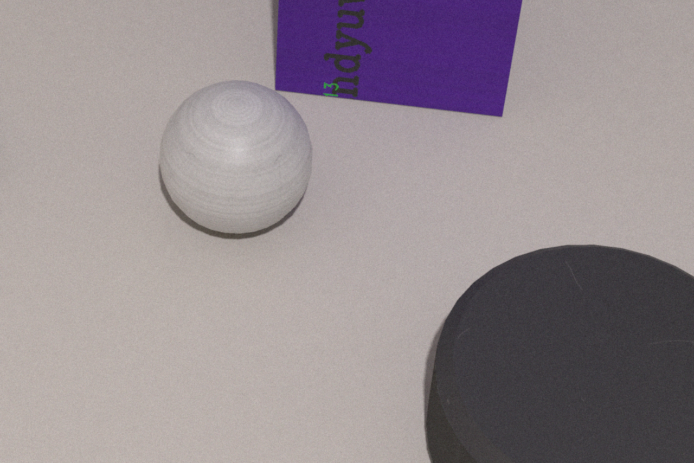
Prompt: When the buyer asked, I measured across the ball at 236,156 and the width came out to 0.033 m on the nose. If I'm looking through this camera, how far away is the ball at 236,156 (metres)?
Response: That's 0.405 m.

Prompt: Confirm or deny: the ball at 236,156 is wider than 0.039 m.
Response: No

